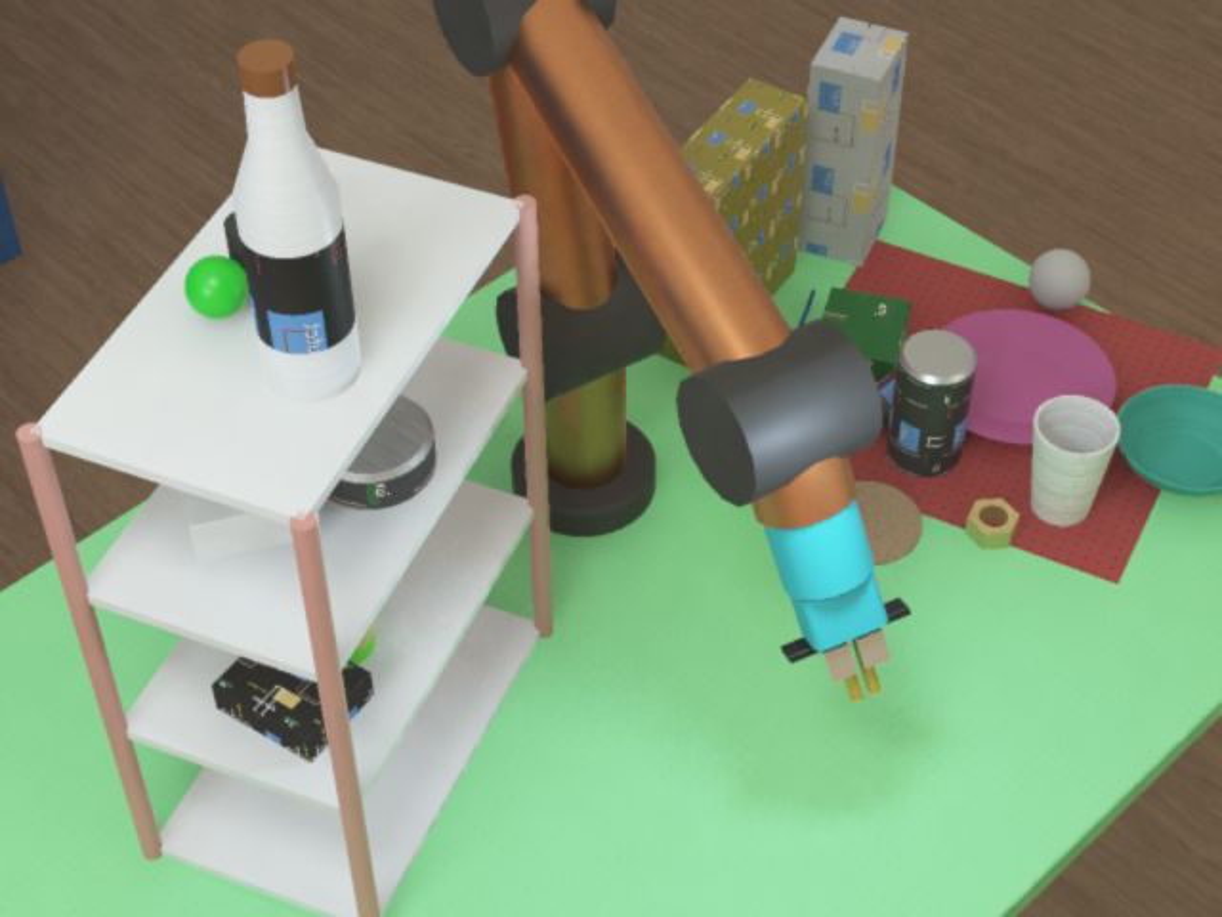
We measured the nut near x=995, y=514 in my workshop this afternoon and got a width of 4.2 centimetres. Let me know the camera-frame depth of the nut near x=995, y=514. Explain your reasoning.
Real span = 4.2 cm (your figure)
Edges: (969, 516), (1014, 531)
Apparent span = sqrt((1014 - 969)^2 + (531 - 516)^2) = 47 px
Focal length ≈ 2110 px
Distance = focal length * real span / apparent span = 2110 * 4.2 / 47 = 188.6 cm
